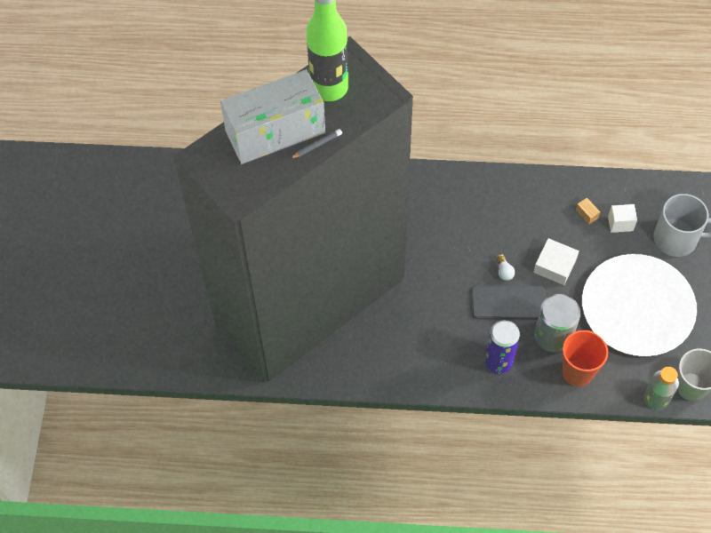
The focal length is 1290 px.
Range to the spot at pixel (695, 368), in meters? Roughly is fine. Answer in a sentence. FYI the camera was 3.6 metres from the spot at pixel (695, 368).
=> It's 3.6 metres away.
